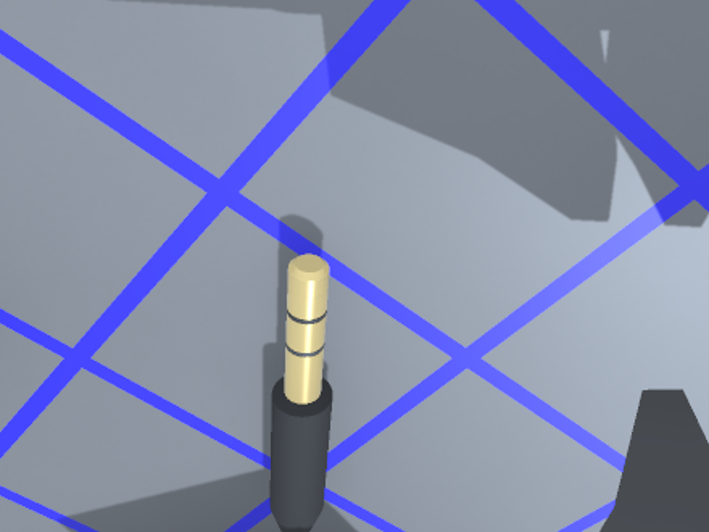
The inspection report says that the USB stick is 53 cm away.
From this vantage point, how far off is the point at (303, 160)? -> About 13 cm.
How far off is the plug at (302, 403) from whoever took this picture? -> Maybe 15.2 cm.
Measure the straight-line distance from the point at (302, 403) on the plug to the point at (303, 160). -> roughly 4.5 cm
